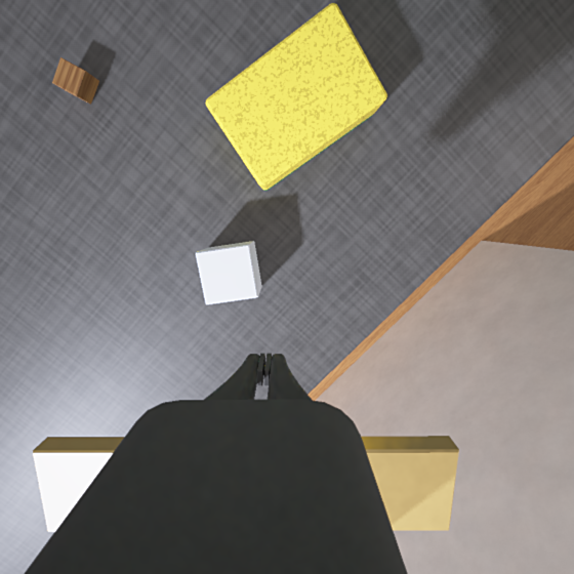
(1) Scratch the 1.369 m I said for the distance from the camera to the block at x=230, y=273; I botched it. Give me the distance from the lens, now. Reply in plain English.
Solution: It's about 0.233 m away.
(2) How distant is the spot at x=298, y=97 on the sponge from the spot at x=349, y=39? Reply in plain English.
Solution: It comes to 0.046 m.
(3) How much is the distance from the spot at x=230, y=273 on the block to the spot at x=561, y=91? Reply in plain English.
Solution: Around 0.282 m, point to point.
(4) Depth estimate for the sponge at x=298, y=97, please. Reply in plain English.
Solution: It's 0.21 m away.
